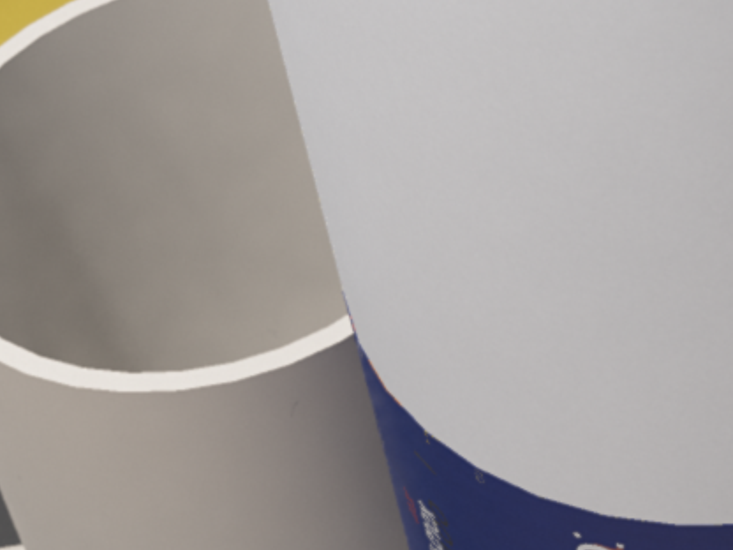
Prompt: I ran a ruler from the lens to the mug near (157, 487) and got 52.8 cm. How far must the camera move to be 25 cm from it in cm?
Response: 27.8 cm

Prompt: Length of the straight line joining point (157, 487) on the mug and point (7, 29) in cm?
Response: 28.9 cm

